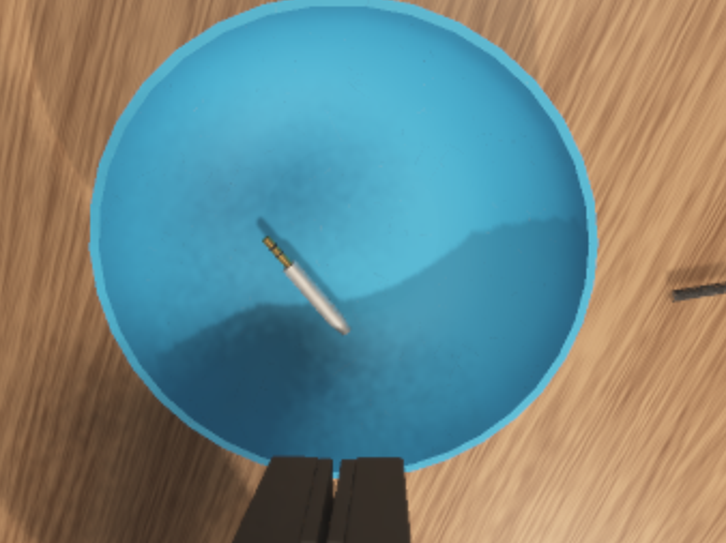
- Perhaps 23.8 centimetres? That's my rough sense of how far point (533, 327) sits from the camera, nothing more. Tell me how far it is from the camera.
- 28 centimetres
